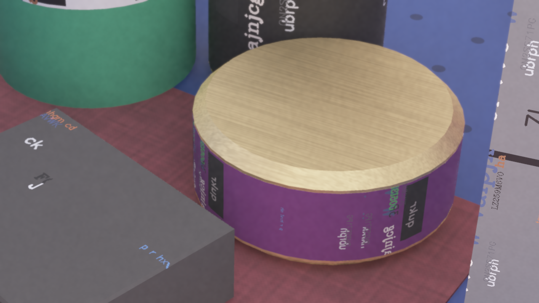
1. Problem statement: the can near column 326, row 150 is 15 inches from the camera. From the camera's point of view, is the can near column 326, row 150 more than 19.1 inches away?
No
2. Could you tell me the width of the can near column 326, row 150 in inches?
3.6
